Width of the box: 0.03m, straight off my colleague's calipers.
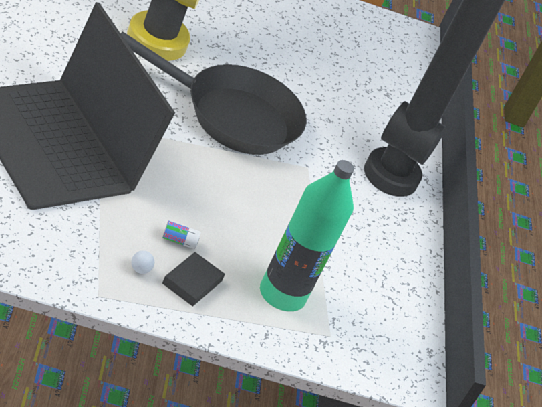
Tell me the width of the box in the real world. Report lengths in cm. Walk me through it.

True span = 3.0 cm (given)
No estimate is needed, so the answer is 3.0 cm.
